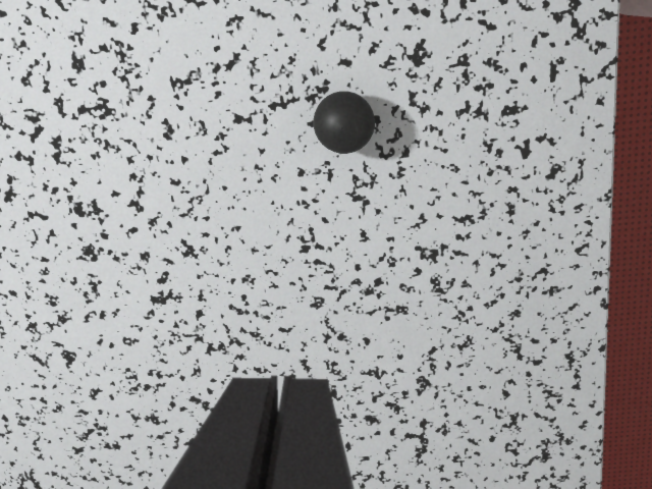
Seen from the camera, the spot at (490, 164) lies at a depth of 436 mm.
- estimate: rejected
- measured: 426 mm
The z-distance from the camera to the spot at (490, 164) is 426 mm.
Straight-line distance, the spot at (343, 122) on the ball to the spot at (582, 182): 173 mm.
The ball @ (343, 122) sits 384 mm from the camera.
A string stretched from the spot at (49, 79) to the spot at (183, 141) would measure 93 mm.
